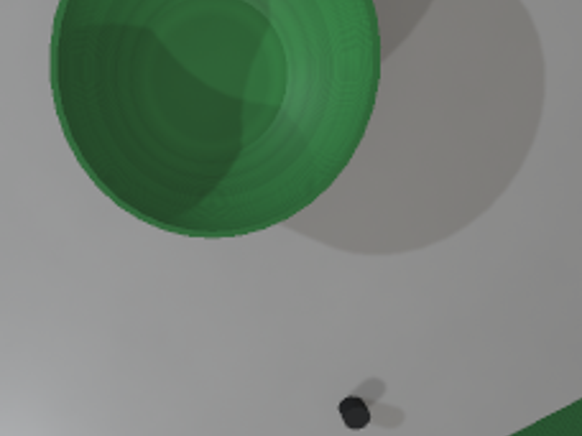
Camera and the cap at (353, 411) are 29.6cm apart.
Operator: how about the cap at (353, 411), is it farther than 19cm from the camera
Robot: yes
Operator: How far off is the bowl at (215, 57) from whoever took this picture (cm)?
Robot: 24.6cm
